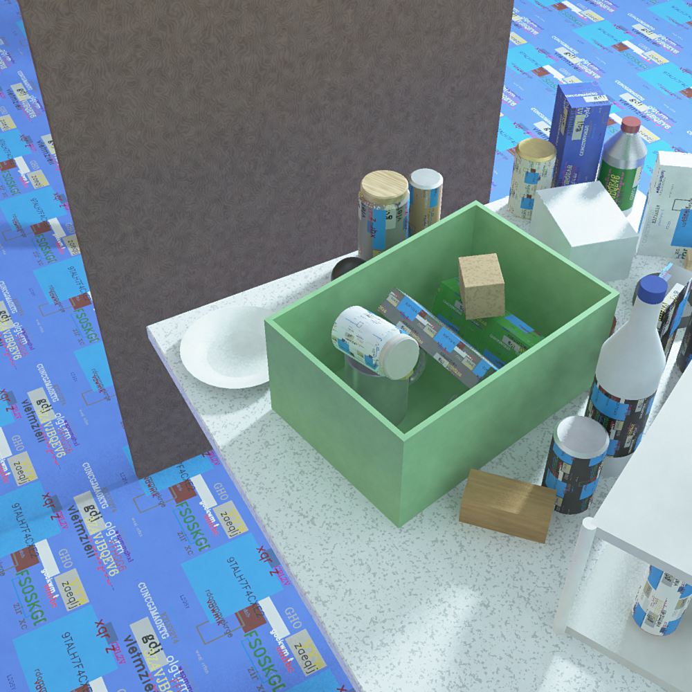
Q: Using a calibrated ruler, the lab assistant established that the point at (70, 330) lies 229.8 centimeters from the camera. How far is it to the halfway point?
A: Going by the figure you gave, it's 114.9 centimeters.
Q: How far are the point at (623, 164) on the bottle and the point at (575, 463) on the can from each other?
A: 56.4 centimeters
